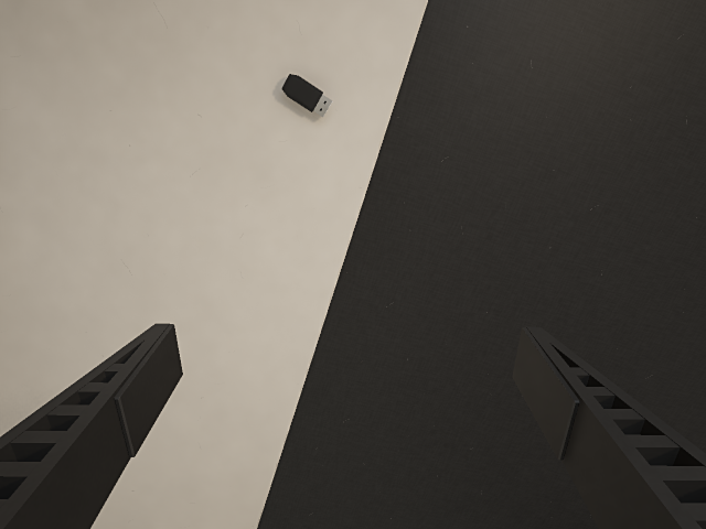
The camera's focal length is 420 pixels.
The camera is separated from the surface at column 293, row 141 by 13.2 inches.
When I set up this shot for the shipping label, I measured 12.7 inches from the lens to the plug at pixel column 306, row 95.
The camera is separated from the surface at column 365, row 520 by 52.5 inches.
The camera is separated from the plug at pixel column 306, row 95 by 12.7 inches.
